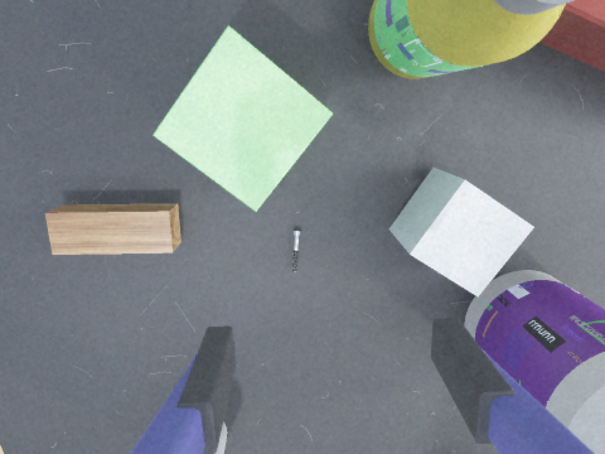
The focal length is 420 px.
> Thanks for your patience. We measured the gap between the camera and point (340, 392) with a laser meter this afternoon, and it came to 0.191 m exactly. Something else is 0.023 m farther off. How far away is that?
Going by the figure you gave, it's 0.214 m.
